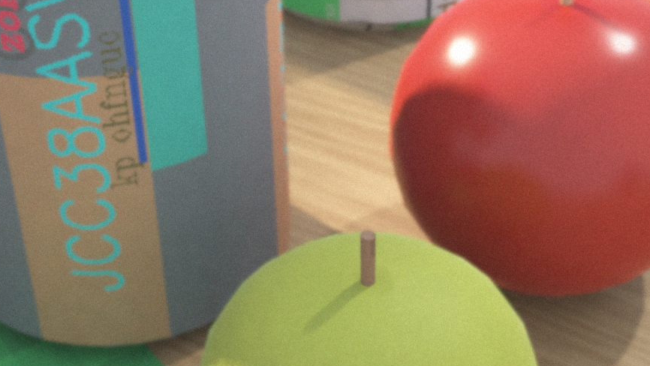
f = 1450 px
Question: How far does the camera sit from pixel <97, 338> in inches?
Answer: 12 in.

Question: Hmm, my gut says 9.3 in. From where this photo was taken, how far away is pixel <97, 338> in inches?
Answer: 12 in.

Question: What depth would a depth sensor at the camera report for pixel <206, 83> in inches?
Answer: 10.9 in.

